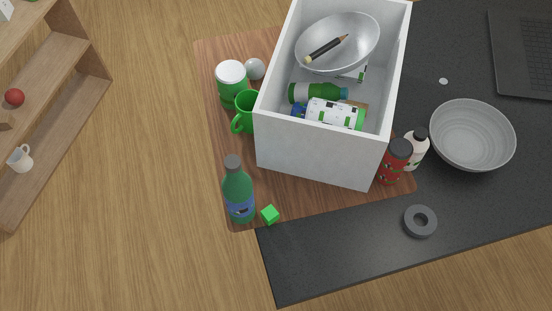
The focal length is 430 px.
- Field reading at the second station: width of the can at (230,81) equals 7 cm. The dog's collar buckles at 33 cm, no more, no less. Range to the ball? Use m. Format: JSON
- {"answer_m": 1.087}
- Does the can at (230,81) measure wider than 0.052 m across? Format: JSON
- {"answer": true}
